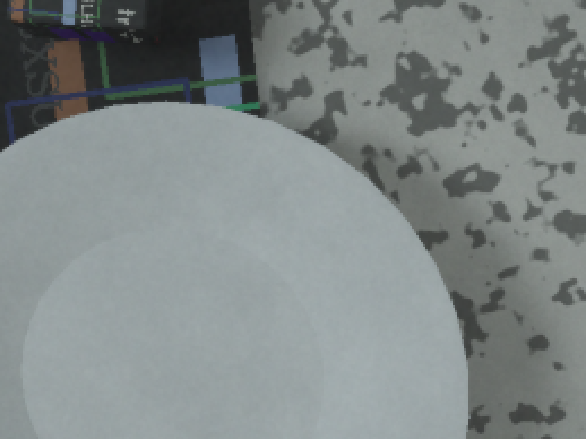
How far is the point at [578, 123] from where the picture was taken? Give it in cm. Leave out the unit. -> 21.7
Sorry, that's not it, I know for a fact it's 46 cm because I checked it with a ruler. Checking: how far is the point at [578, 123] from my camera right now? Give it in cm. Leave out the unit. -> 46
